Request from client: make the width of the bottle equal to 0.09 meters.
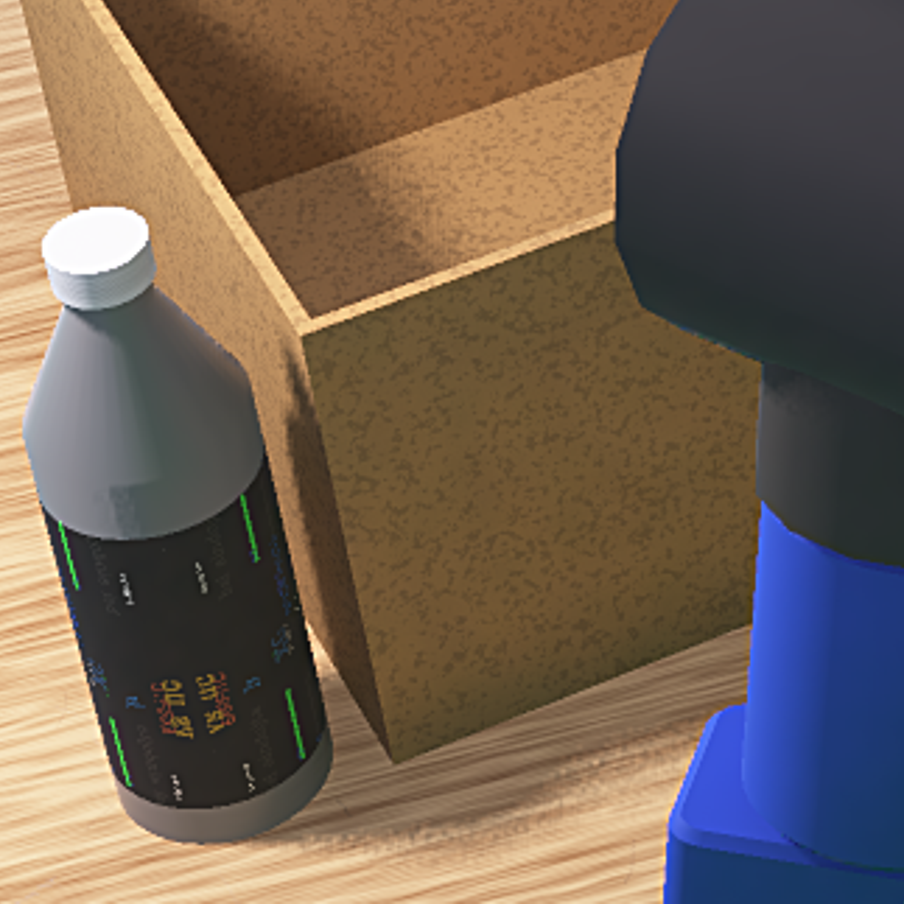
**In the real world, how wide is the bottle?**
I'd say 0.07 meters.

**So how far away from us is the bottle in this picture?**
Maybe 1.48 meters.

